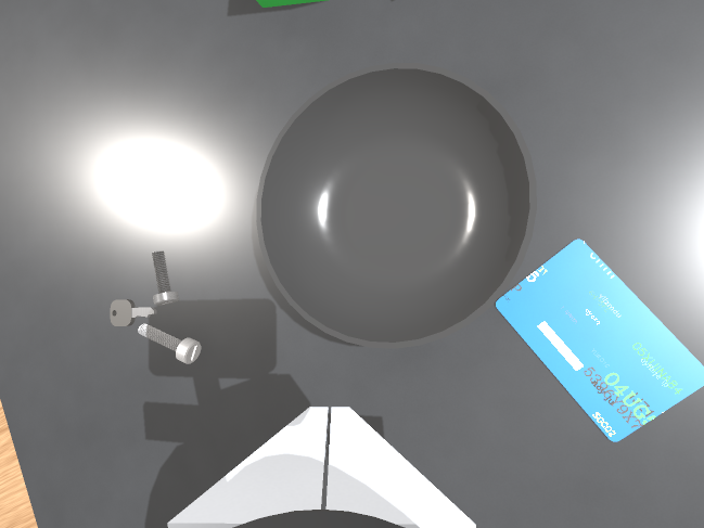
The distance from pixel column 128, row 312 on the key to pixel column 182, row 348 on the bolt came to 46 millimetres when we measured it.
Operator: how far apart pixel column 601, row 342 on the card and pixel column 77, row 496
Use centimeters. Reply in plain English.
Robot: In the real scene, pixel column 601, row 342 on the card and pixel column 77, row 496 are separated by 27.6 centimeters, point to point.
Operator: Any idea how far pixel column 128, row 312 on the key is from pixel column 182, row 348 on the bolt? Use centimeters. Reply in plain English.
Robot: The straight-line distance between pixel column 128, row 312 on the key and pixel column 182, row 348 on the bolt is 4.6 centimeters.
